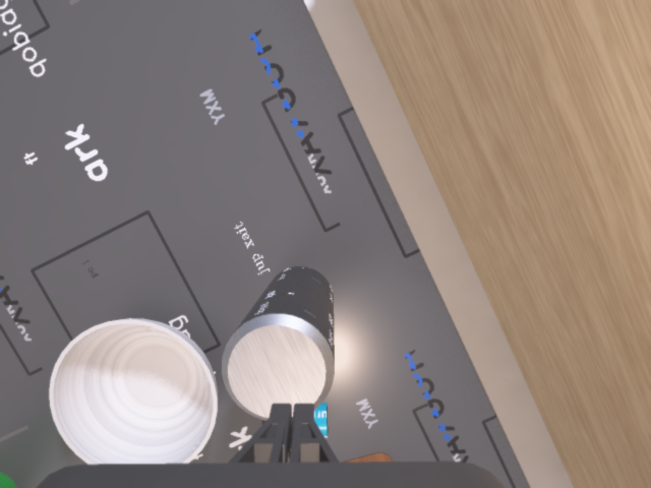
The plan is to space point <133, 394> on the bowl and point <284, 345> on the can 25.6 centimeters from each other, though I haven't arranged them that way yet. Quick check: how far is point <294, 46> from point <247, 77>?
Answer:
4.2 centimeters
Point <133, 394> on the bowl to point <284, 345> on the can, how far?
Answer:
21.4 centimeters
